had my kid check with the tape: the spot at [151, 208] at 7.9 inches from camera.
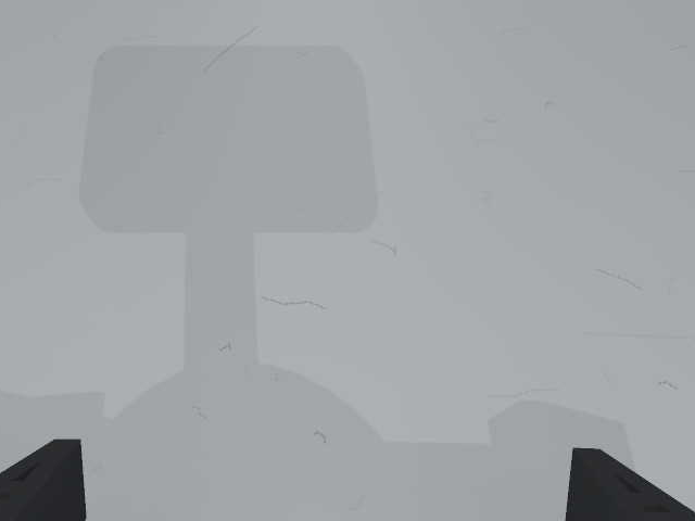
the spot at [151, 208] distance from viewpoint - 7.9 inches
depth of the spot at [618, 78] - 9 inches
